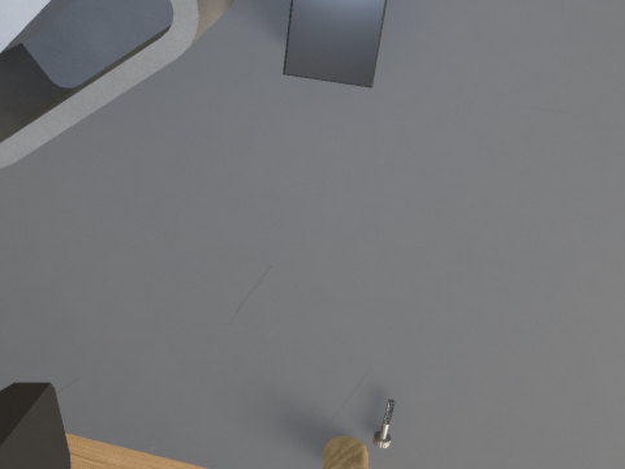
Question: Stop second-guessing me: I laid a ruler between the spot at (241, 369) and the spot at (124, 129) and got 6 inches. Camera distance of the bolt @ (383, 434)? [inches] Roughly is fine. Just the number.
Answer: 17

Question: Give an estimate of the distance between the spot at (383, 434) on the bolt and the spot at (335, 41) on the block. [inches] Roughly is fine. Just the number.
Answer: 9

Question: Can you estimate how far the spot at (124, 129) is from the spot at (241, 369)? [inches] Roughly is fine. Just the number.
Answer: 6

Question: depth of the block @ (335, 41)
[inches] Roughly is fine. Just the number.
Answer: 12

